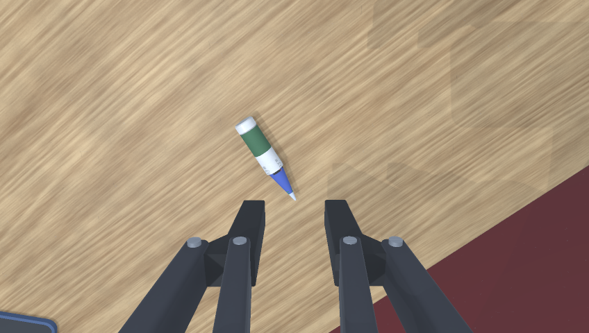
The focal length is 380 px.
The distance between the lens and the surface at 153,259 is 379 millimeters.
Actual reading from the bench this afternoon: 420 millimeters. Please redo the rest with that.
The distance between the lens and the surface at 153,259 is 420 millimeters.
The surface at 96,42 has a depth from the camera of 348 millimeters.
